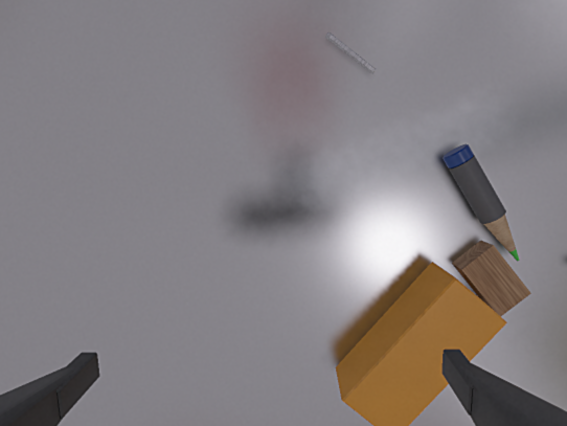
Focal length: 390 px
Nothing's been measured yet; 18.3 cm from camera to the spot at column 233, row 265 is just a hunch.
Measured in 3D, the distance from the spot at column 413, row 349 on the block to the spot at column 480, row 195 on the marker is 11.3 cm.
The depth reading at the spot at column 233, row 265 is 29 cm.
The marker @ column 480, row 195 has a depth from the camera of 26 cm.
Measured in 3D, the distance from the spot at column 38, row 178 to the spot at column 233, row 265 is 15.3 cm.
